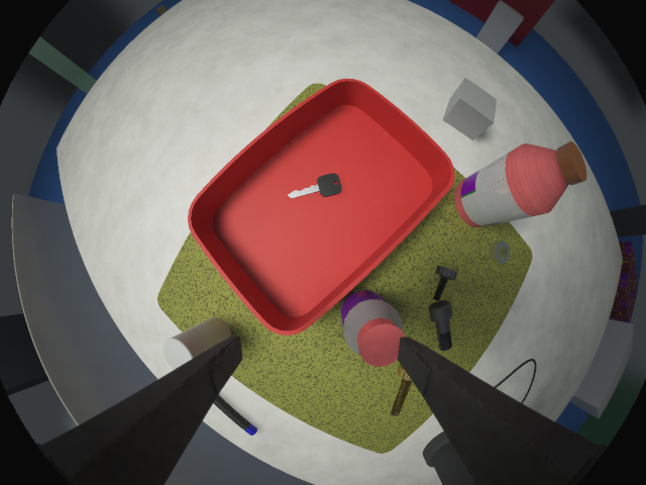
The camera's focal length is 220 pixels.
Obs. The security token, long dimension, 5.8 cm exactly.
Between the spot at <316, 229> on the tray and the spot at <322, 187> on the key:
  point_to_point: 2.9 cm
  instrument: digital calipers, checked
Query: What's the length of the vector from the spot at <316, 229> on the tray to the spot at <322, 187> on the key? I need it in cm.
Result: 2.9
